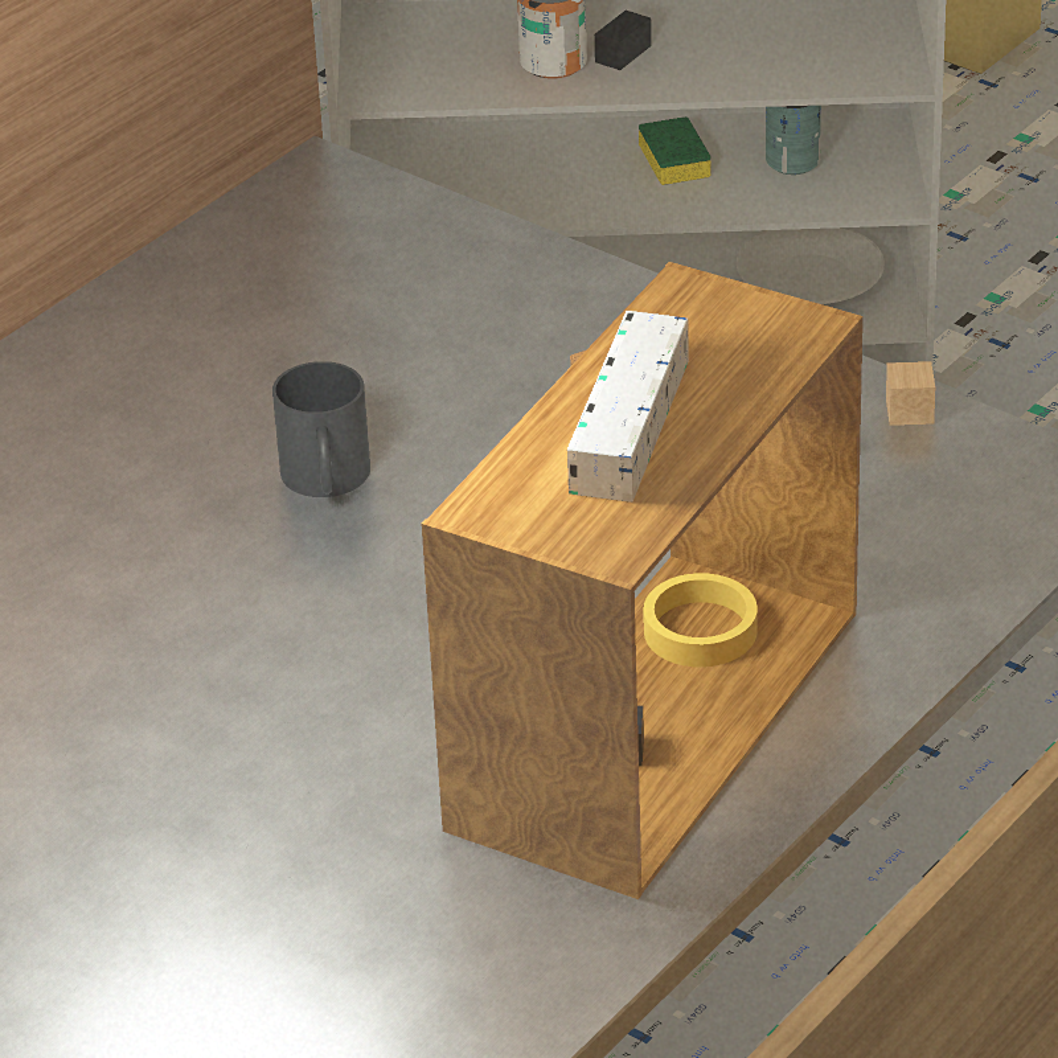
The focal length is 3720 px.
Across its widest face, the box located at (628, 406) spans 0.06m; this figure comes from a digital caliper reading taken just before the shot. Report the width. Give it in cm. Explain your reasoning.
Actual size: about 6.0 cm (from the question)
Answer: 6.0 cm
